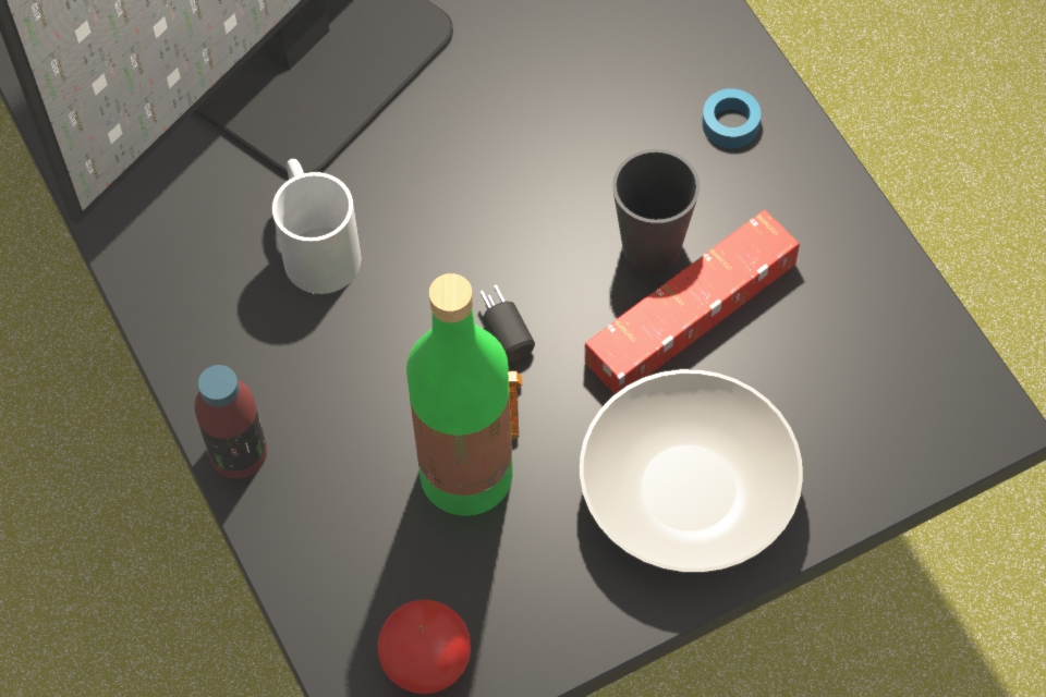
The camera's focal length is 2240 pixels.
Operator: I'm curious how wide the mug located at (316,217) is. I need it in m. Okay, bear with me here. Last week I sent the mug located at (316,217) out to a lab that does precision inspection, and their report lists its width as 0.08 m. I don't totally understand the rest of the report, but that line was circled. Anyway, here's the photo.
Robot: 0.08 m
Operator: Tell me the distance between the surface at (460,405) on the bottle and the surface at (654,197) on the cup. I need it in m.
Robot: approx. 0.44 m
